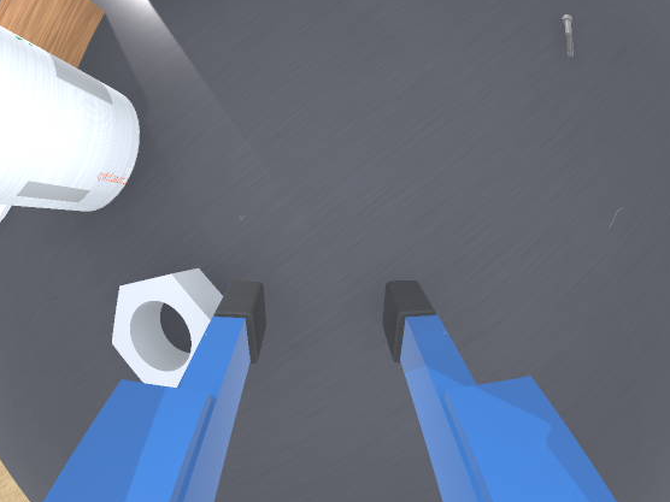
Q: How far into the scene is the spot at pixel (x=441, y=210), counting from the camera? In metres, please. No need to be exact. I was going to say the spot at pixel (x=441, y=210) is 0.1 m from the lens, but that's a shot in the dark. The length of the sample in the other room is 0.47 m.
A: 0.12
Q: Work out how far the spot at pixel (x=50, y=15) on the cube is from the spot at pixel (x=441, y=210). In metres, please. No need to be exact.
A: 0.18
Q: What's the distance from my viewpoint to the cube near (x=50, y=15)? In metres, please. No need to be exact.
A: 0.09
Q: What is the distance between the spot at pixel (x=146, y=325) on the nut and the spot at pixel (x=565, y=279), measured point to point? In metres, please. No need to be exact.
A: 0.16
